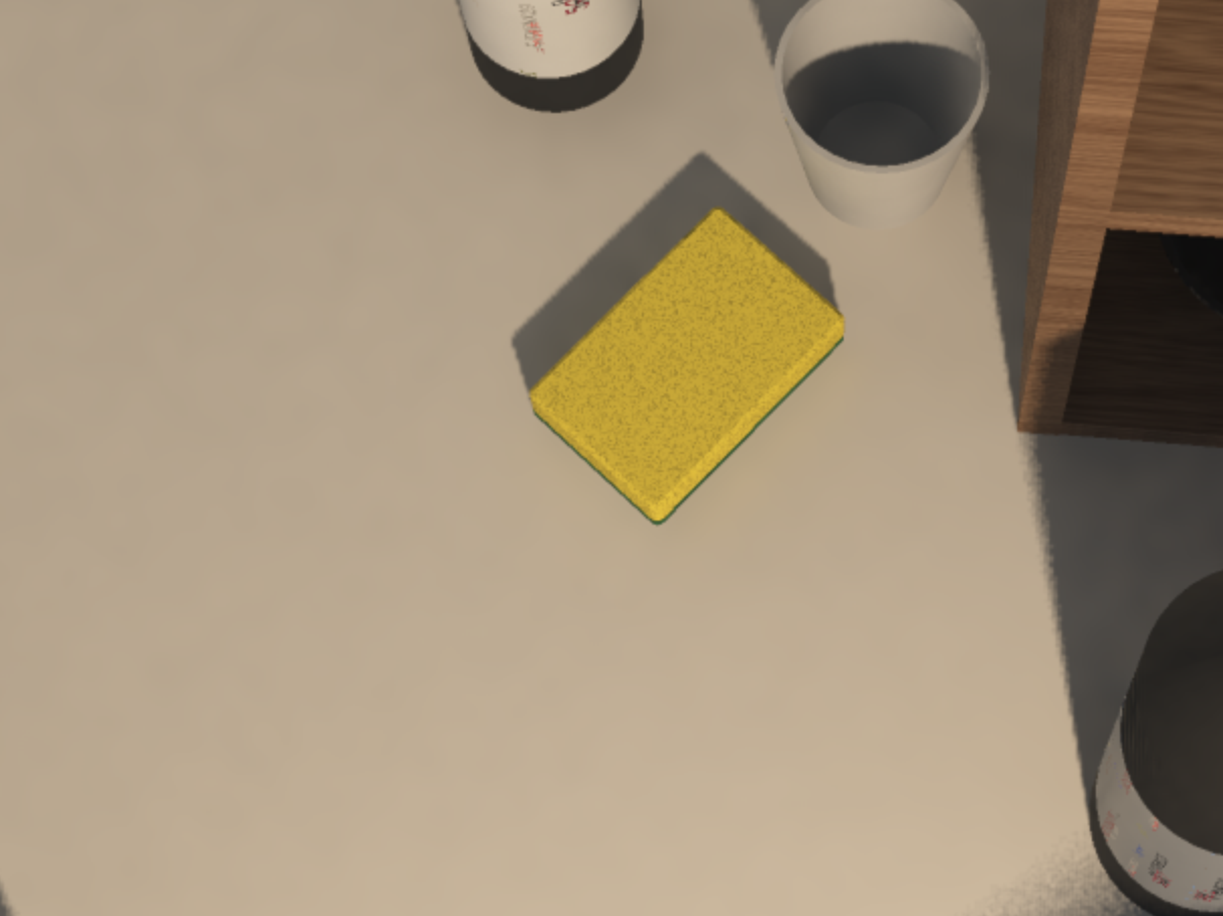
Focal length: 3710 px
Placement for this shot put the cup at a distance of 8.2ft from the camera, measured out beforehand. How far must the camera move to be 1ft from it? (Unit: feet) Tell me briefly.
Going by the figure you gave, it's 7.2ft.
